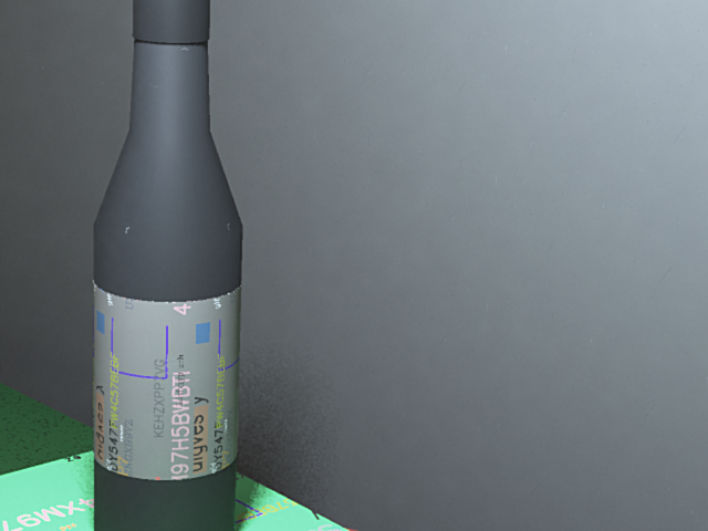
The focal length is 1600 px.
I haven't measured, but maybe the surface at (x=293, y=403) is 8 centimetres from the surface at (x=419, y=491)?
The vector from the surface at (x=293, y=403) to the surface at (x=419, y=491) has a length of 11 centimetres.
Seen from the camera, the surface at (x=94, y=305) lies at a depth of 65 centimetres.
